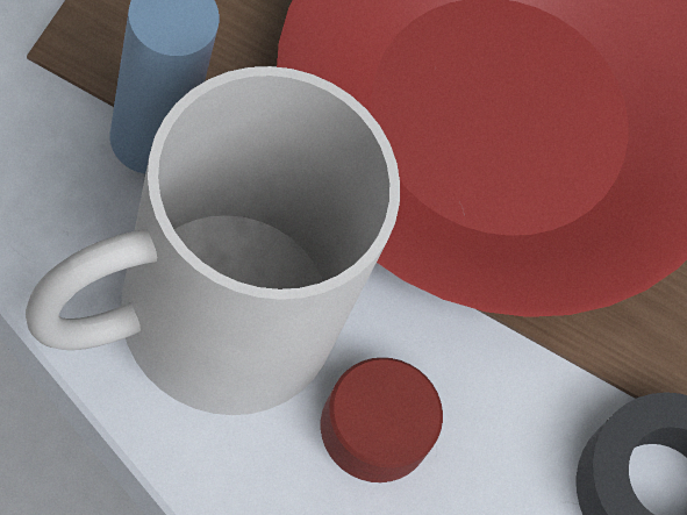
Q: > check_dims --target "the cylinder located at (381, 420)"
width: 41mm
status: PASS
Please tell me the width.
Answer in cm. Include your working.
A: Real size = 4.1 cm (as stated)
No estimate is needed, so the answer is 4.1 cm.
